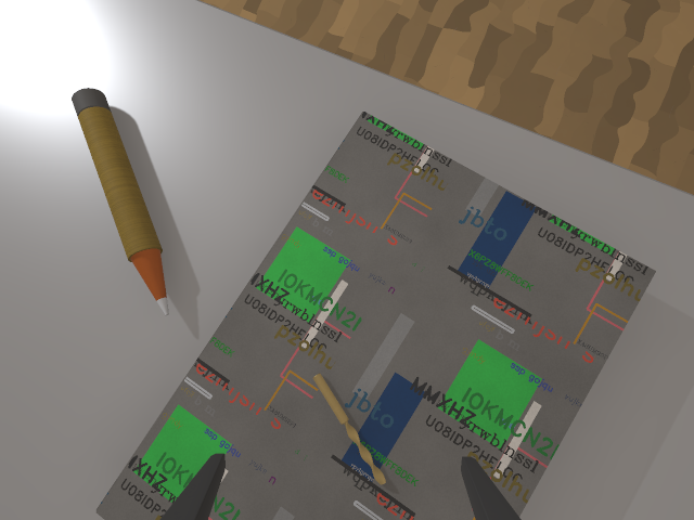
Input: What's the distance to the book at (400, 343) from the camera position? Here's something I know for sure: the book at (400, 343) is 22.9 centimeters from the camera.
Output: 22.9 centimeters
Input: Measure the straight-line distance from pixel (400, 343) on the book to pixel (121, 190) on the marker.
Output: 19.4 centimeters
